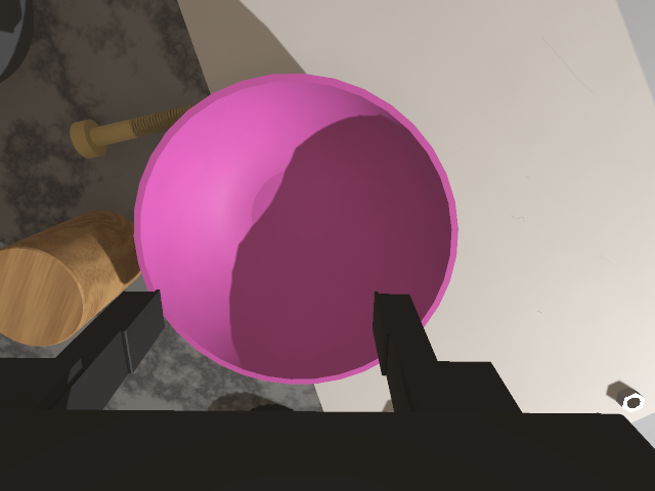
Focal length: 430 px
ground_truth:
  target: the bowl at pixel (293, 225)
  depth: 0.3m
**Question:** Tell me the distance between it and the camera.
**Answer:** 0.3m

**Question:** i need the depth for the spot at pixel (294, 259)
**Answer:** 0.308m

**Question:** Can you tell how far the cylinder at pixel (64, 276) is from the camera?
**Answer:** 0.225m

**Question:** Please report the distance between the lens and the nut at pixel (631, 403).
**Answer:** 0.347m

